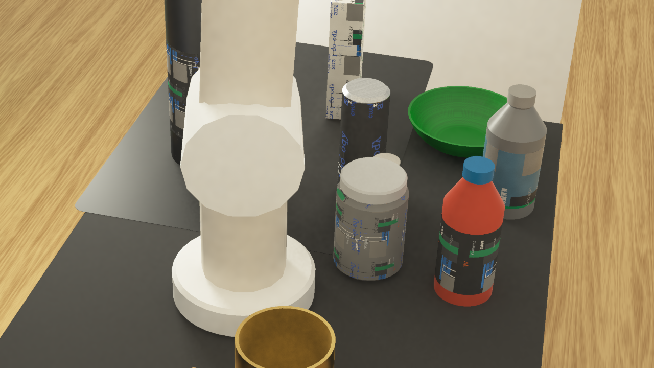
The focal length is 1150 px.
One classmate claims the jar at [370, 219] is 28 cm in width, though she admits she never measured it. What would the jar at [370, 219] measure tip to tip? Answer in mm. The overall length of the jar at [370, 219] works out to 128 mm.
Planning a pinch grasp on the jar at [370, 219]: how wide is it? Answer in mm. The width of the jar at [370, 219] is 72 mm.
